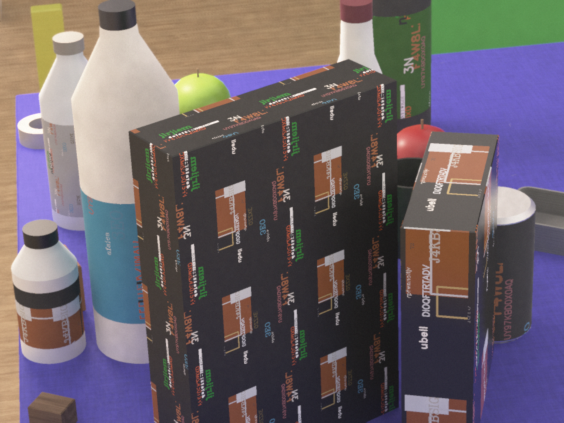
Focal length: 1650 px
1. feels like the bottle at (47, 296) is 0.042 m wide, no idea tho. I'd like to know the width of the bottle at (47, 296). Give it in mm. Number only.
56
